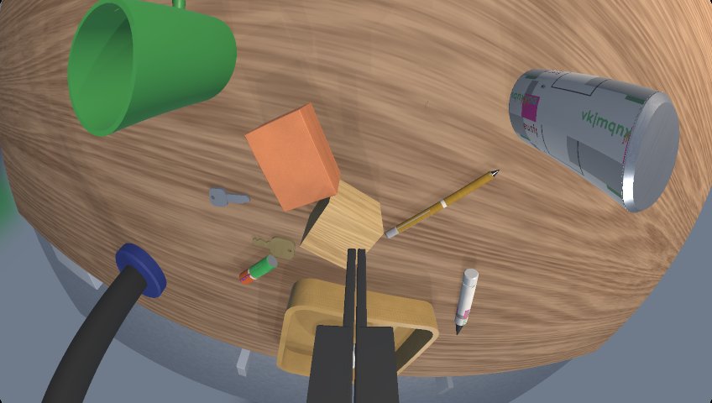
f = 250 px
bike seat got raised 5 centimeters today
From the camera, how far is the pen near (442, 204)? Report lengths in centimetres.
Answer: 20.3 centimetres
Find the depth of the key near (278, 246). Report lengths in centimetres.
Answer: 23.1 centimetres
